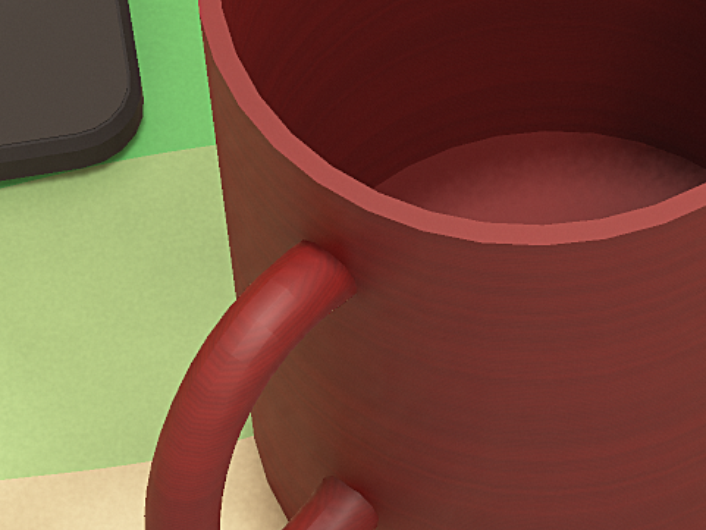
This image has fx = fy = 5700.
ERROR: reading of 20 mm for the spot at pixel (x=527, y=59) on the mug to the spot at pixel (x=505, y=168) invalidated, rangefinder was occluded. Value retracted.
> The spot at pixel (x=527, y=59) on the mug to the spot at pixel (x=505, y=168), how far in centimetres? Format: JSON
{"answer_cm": 2.1}
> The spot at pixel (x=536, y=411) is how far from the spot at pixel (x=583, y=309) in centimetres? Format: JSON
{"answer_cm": 2.7}
